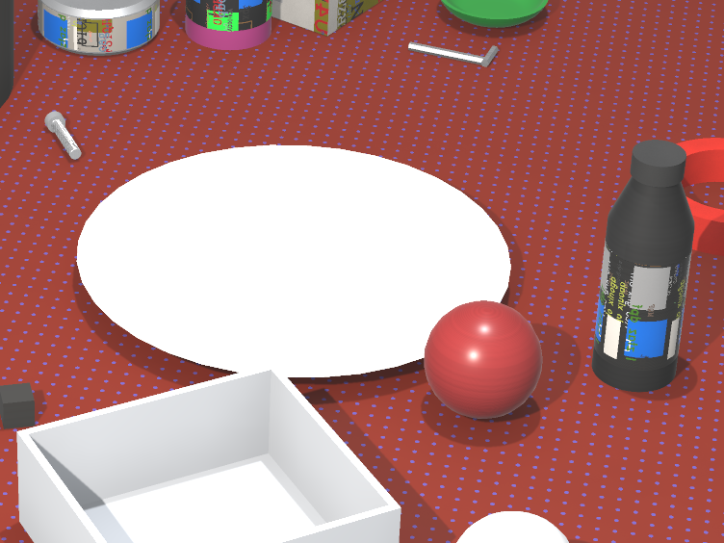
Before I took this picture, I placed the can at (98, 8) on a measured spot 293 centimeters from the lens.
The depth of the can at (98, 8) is 293 centimeters.
